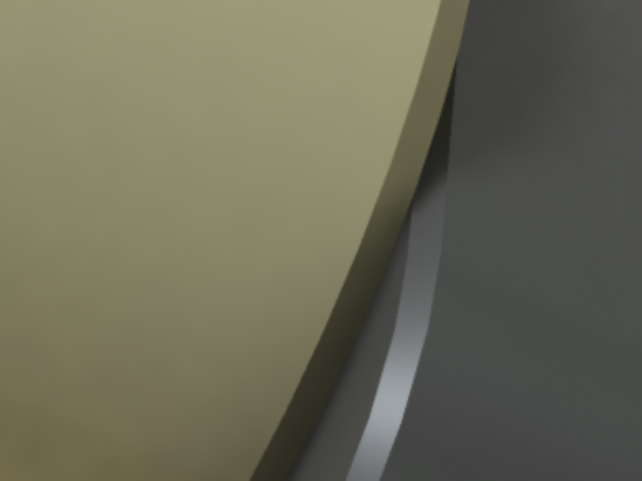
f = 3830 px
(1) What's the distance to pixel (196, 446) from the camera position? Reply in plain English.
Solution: It's roughly 27 cm from the lens.
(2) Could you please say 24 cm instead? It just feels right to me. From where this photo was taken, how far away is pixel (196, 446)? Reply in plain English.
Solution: Looks like 27 cm.
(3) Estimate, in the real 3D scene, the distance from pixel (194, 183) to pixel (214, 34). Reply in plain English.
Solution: 1.1 cm
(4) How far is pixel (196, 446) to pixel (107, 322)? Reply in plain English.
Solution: Close to 1.1 cm.
